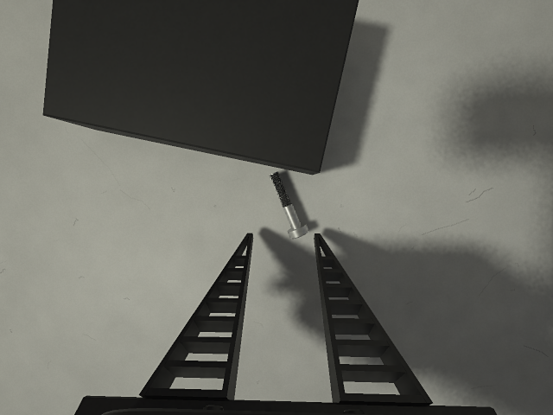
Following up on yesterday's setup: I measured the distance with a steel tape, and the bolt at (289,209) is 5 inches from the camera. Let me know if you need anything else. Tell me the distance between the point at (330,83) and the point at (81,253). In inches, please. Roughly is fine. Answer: Straight line: 7 inches.
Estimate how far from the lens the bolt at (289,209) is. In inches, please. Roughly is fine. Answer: 5 inches, going by the figure you gave.
